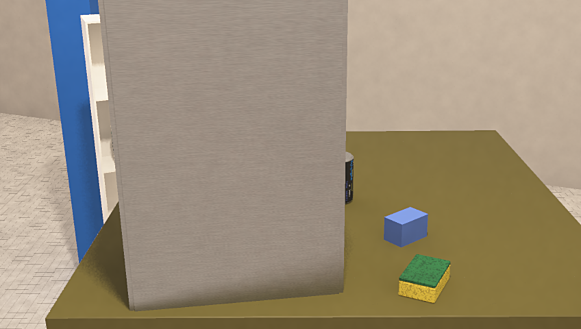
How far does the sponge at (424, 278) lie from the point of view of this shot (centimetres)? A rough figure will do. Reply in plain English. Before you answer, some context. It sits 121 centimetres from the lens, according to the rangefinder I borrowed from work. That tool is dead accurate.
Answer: The distance between the lens and the sponge at (424, 278) is 121 centimetres.
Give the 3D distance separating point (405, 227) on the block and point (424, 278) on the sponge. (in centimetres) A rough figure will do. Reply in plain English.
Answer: Point (405, 227) on the block and point (424, 278) on the sponge are 20 centimetres apart.
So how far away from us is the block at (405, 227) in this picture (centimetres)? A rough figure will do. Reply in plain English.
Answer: The range from the camera to the block at (405, 227) is 139 centimetres.
